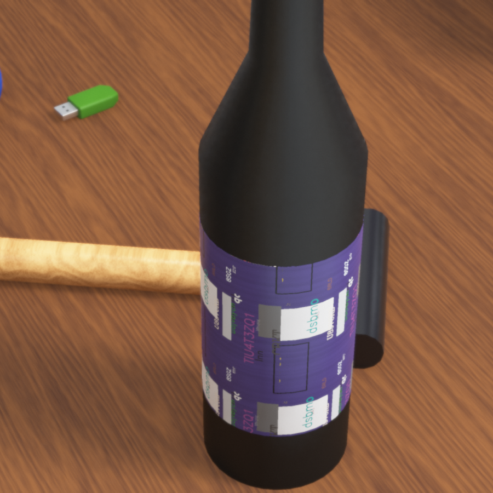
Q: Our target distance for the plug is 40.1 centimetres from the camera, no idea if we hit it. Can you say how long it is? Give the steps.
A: Distance from the camera ≈ 99.6 cm
Opposite edges: (56, 114), (116, 92)
Size in the image = √((116 - 56)² + (114 - 92)²) = 64 px
Focal length ≈ 1470 px
True size = distance from the camera × size in the image / focal length = 99.6 × 64 / 1470 = 4.3 cm
